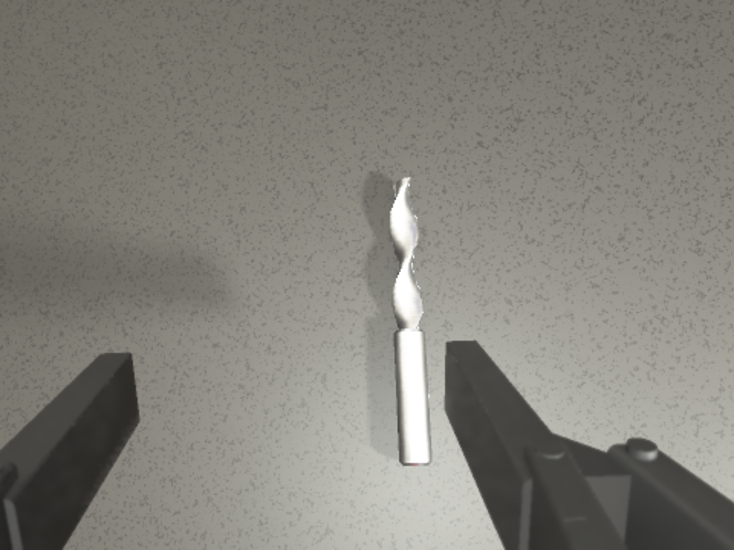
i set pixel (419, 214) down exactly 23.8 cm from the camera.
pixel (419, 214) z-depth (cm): 23.8
